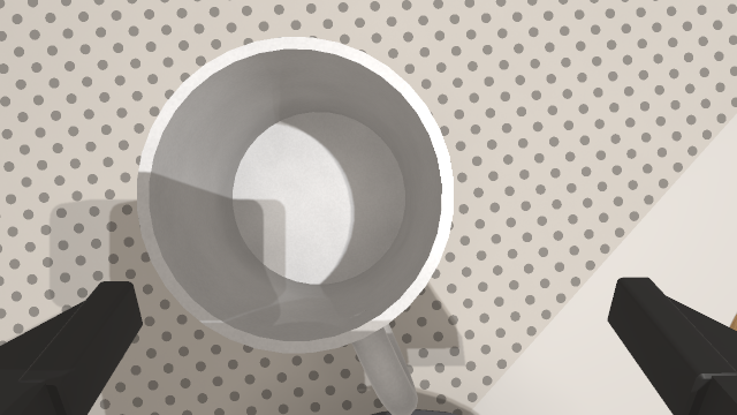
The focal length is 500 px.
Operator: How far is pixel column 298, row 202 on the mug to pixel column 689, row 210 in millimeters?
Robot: 170 mm
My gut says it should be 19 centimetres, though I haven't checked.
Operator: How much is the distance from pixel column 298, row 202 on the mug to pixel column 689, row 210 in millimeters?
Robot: 170 mm
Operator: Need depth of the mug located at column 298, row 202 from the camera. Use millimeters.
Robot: 207 mm
